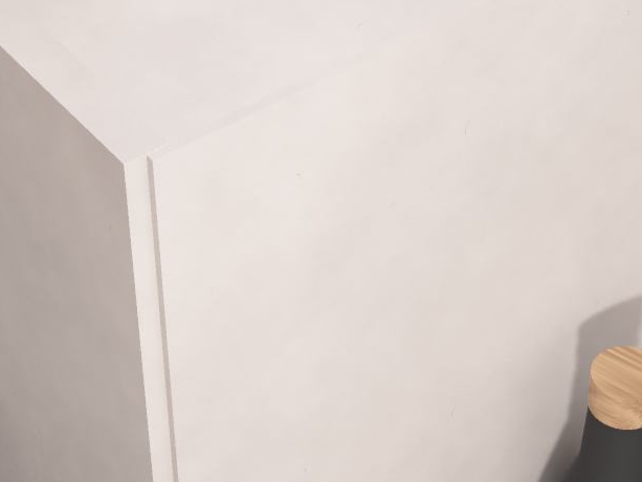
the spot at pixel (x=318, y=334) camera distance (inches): 31.2
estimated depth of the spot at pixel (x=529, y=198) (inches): 32.5
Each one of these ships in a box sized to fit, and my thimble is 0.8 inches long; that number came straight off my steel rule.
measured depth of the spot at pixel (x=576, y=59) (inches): 31.3
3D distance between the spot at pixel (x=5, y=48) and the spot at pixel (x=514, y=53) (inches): 7
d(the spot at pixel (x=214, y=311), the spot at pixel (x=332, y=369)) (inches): 3.1
